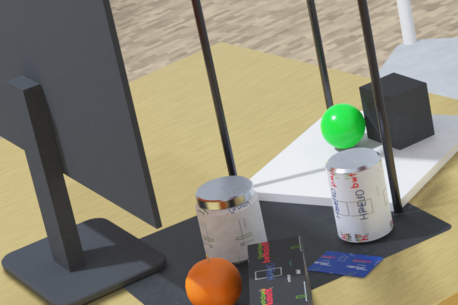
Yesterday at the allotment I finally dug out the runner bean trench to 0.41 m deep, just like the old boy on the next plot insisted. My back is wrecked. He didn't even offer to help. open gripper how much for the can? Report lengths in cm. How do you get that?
Depth ~ 216.4 cm
Edge pixels: (332, 201), (387, 190)
Size in pixels = sqrt((387 - 332)**2 + (201 - 190)**2) = 56 px
Focal length ~ 1650 px
Physical size = depth * size in pixels / focal length = 216.4 * 56 / 1650 = 7.3 cm
